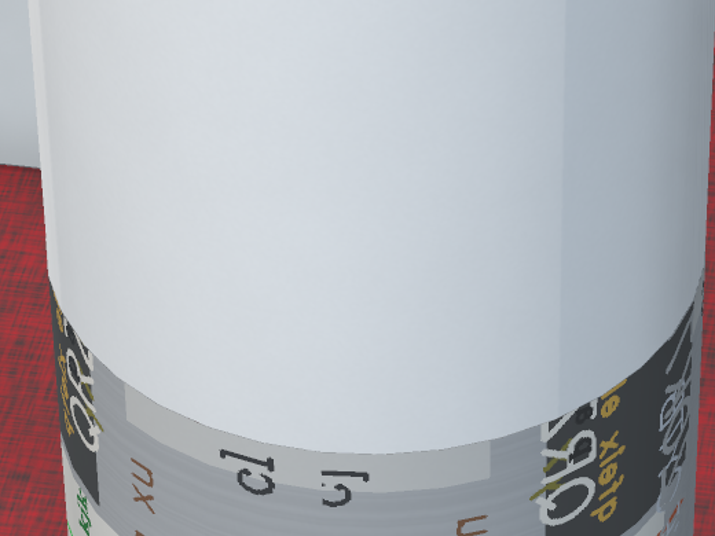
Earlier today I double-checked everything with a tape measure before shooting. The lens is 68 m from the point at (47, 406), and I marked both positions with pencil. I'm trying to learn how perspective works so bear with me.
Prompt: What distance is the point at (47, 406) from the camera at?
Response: About 68 inches, going by the photo. Is 68 m a typo?

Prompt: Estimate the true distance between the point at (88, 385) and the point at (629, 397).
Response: about 3 inches

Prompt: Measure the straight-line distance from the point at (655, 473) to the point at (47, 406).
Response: about 45 inches

